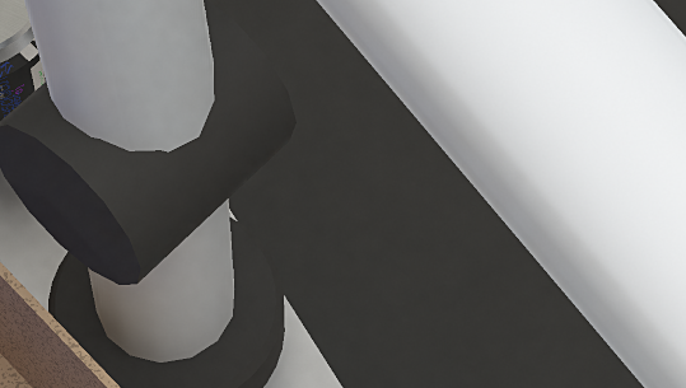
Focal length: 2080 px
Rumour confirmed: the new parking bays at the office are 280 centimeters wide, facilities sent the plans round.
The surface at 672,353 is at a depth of 53.1 centimeters.
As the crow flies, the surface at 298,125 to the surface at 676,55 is 132.8 centimeters.
